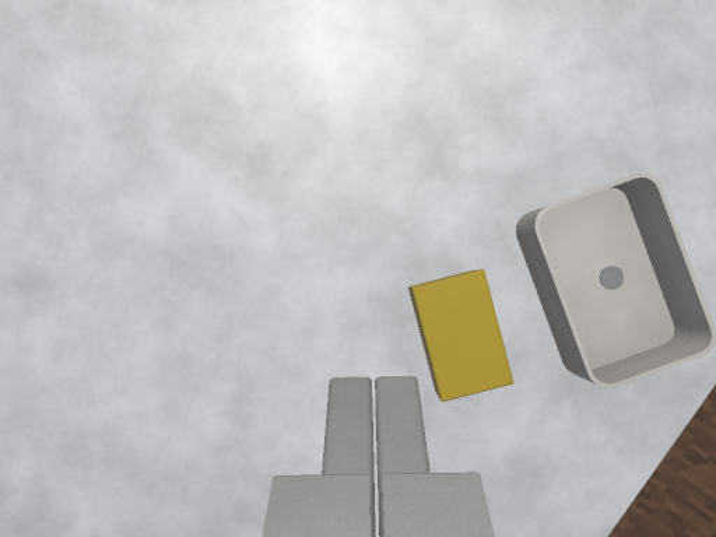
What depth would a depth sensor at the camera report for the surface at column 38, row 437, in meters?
0.45m.
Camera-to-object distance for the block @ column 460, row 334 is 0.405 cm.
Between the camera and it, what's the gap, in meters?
About 0.405m, going by the photo. Is 0.405 cm a typo?
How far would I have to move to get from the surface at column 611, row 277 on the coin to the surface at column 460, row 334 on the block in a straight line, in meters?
0.146m.
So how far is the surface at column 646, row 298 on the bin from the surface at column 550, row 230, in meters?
0.1m.
